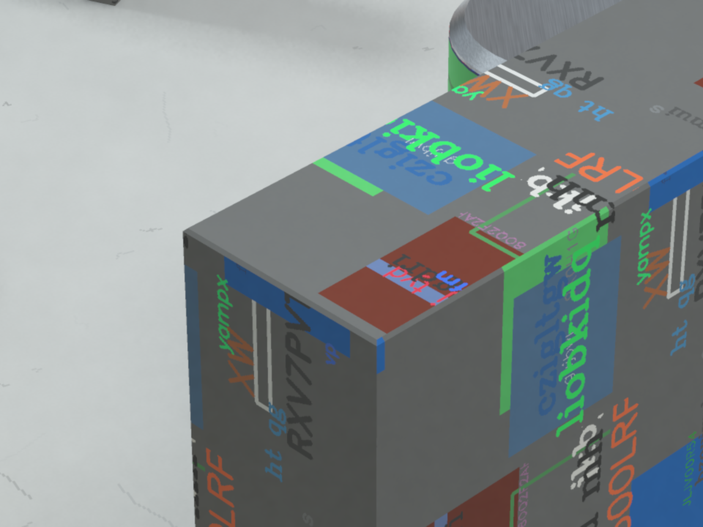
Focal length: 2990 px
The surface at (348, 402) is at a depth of 24 inches.
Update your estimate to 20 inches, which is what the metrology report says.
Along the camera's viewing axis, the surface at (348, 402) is 20 inches out.
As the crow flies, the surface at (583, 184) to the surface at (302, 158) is 10.6 inches.
